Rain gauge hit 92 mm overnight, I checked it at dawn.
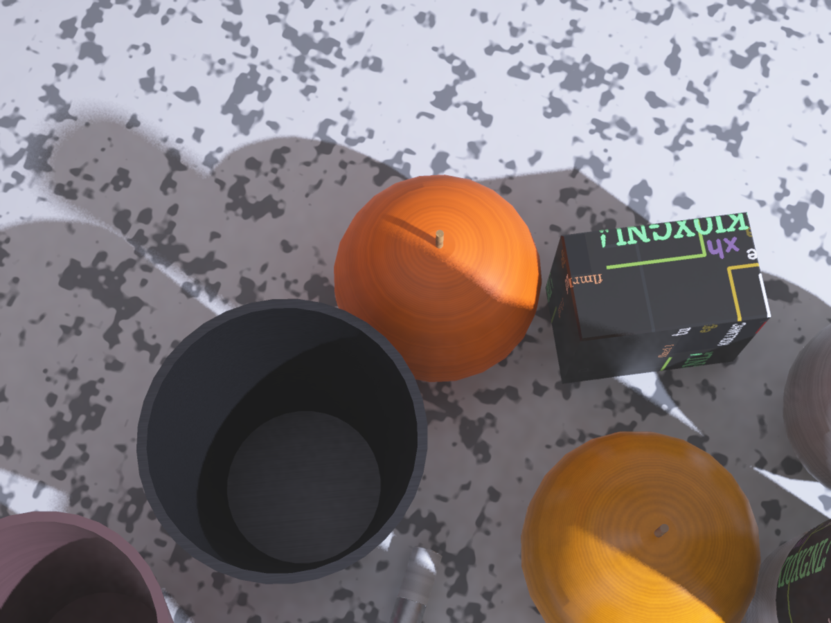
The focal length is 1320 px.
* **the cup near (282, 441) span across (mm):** 86
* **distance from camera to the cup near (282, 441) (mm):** 469
